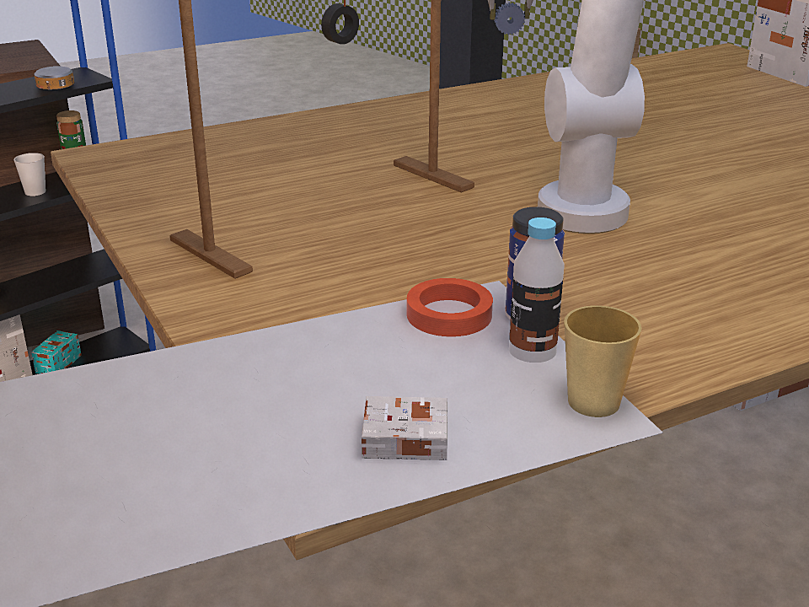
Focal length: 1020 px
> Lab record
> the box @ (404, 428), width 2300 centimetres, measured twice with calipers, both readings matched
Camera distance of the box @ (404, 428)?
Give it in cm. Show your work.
2300 centimetres can't be right, so I'll go by the picture.
Physical size: about 8.5 cm
Opposite edges: (362, 427), (447, 429)
Size in pixels = sqrt((447 - 362)^2 + (429 - 427)^2) = 85 px
Distance = focal length * physical size / size in pixels = 1020 * 8.5 / 85 = 102.0 cm
